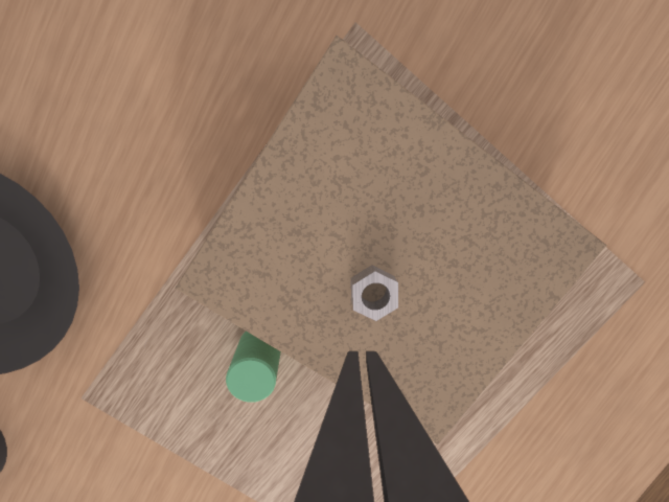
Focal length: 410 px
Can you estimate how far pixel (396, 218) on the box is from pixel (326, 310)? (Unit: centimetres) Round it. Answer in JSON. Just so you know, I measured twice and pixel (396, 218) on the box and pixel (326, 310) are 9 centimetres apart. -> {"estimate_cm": 9}
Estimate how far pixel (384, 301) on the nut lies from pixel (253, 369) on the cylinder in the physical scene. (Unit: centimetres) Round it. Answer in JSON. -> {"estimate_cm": 14}
